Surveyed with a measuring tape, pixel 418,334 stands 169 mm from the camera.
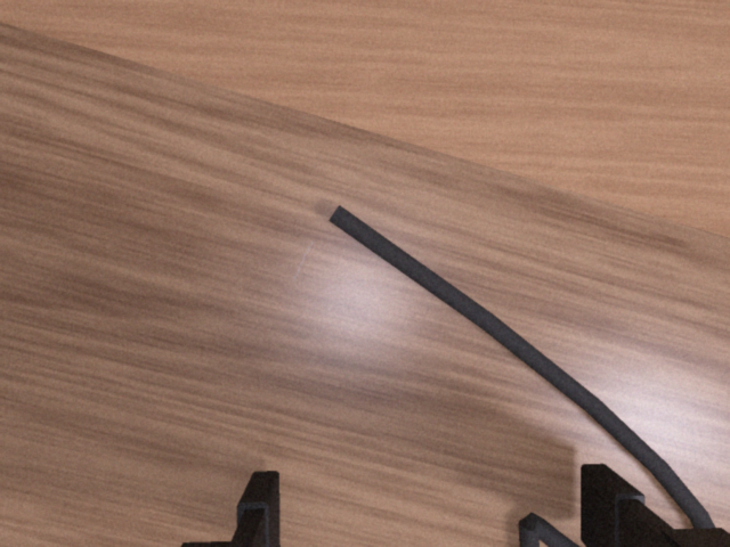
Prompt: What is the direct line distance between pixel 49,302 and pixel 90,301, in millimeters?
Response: Straight line: 15 mm.

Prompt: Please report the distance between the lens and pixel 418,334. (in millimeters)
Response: The answer is 169 mm.

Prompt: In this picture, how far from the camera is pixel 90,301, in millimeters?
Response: 162 mm from the camera.

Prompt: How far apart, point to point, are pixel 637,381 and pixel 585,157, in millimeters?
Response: Straight line: 95 mm.

